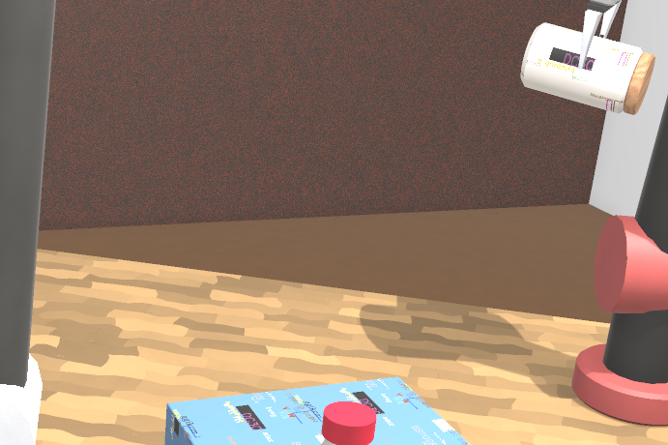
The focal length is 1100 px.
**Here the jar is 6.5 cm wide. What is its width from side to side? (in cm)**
6.5

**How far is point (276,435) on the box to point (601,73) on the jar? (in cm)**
56.5

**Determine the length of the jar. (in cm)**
12.2

